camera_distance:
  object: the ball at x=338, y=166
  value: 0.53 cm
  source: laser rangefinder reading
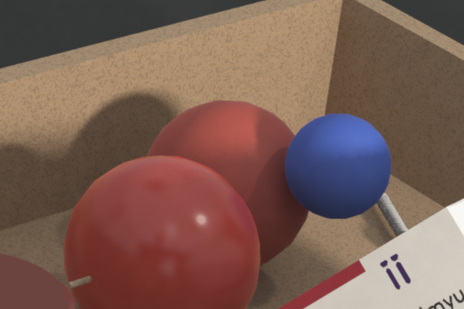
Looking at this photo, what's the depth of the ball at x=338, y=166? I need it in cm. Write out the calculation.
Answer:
0.53 cm can't be right, so I'll go by the picture.
Actual size ≈ 4.2 cm
Endpoints: (285, 166), (391, 166)
Apparent size = 391 - 285 = 106 px
Focal length ≈ 2470 px
Depth = focal length × actual size / apparent size = 2470 × 4.2 / 106 = 97.9 cm
